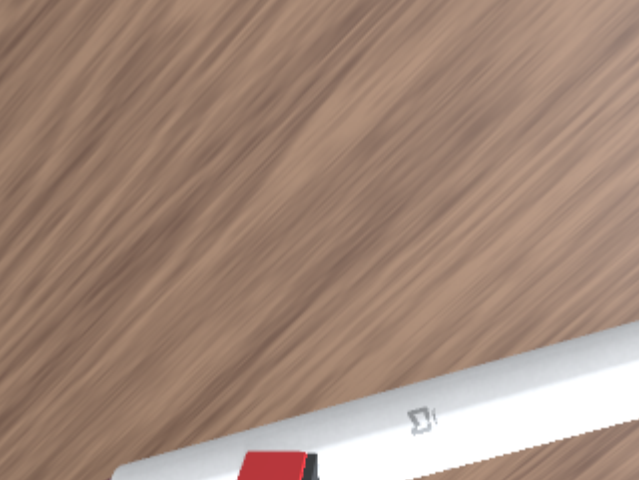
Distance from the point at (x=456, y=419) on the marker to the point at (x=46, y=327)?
66 millimetres
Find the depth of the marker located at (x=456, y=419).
155 millimetres
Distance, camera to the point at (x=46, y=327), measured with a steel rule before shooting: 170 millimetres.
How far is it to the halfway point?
85 millimetres
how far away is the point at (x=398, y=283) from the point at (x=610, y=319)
33 millimetres
